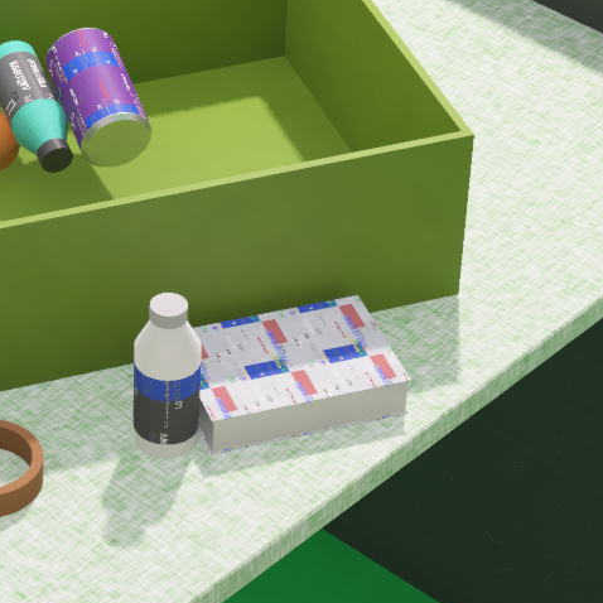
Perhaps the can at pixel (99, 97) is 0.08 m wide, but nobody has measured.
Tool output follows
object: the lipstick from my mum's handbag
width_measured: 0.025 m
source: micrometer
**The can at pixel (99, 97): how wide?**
0.07 m

